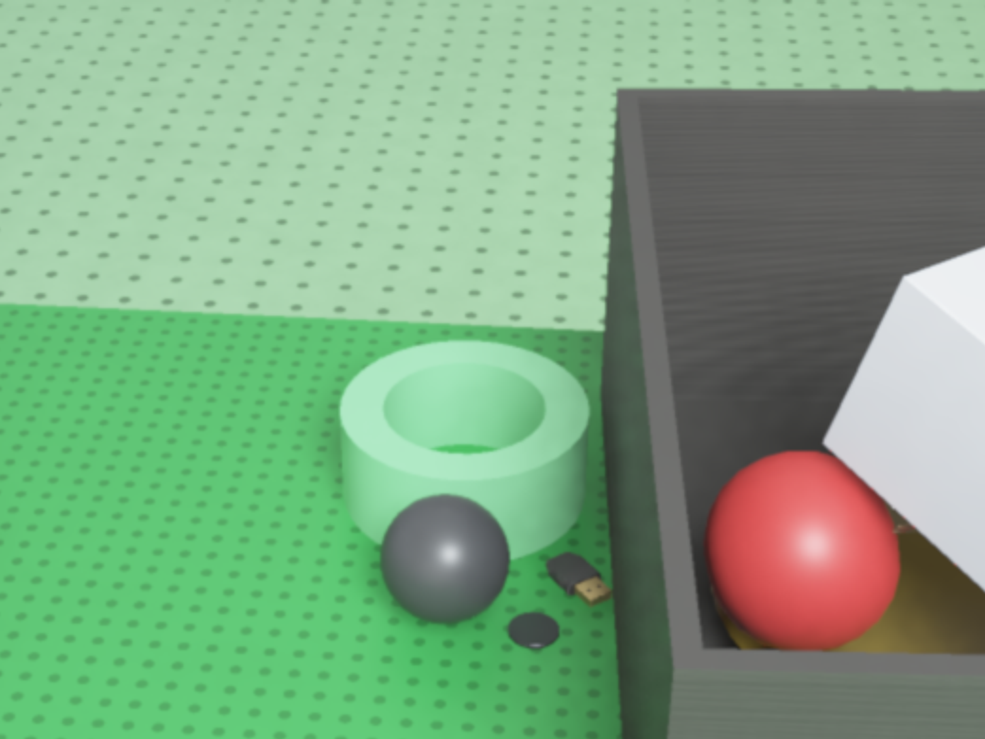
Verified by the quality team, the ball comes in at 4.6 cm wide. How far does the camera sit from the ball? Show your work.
True span: about 4.6 cm, as given
Edge pixels: (380, 558), (509, 558)
Apparent span = 509 - 380 = 129 px
Focal length: about 1890 px
Distance = focal length * true span / apparent span = 1890 * 4.6 / 129 = 67.4 cm
